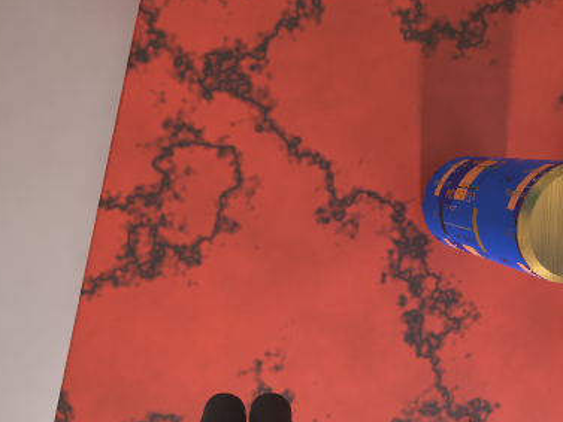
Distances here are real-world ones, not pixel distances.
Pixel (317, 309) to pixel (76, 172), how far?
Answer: 0.695m
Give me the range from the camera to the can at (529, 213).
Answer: 0.315m
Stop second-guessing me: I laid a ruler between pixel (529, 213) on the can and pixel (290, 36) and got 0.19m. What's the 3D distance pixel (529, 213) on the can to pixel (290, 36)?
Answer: 0.19m
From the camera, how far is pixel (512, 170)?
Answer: 0.349m
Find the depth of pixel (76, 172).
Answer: 1.006m
